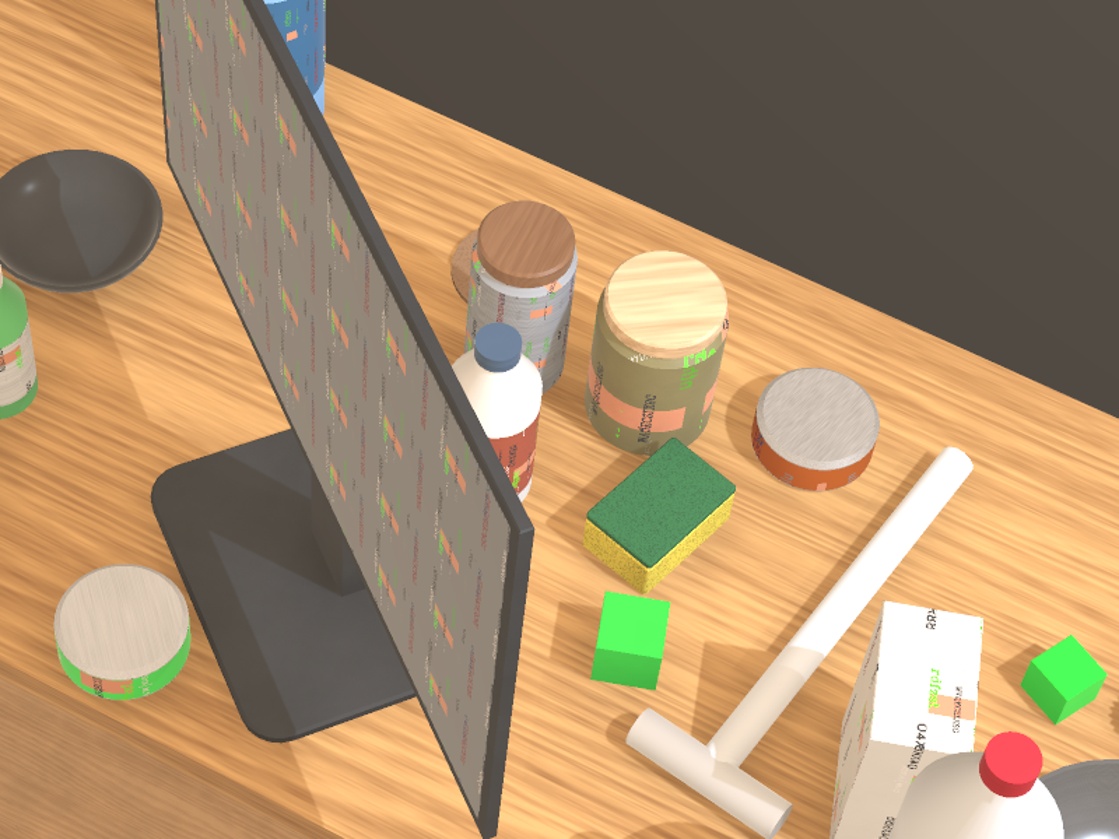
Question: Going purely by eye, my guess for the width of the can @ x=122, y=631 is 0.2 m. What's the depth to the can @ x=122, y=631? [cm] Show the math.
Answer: True size ≈ 8.4 cm
Edge pixels: (55, 632), (189, 632)
Size in pixels = 189 - 55 = 134 px
Focal length ≈ 2670 px
Depth = focal length * true size / size in pixels = 2670 * 8.4 / 134 = 167.4 cm
